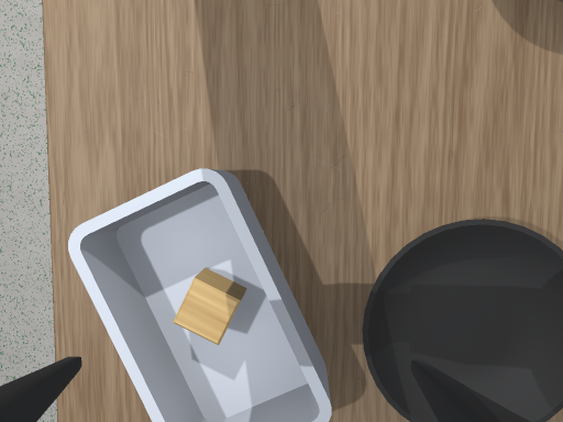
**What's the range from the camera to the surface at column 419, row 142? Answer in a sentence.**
The camera is separated from the surface at column 419, row 142 by 247 mm.

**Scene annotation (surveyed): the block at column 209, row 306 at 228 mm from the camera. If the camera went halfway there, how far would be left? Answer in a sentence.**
That would be 114 mm.

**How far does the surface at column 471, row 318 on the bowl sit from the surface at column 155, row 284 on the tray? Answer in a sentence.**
As the crow flies, the surface at column 155, row 284 on the tray to the surface at column 471, row 318 on the bowl is 190 mm.

